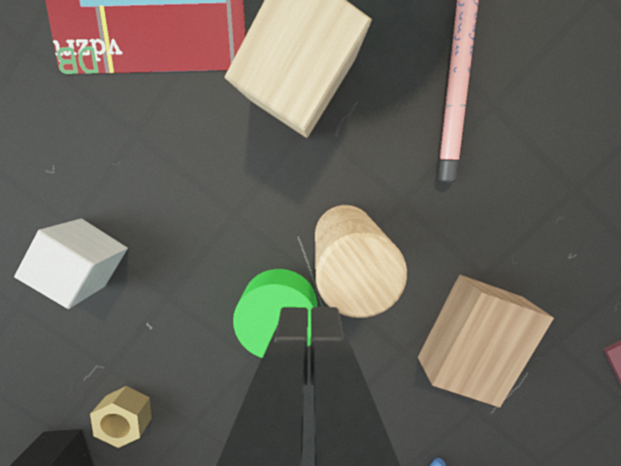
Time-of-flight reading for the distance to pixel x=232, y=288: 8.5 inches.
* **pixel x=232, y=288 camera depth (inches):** 8.5
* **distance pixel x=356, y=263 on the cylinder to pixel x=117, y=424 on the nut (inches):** 9.3
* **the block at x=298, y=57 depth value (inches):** 5.1
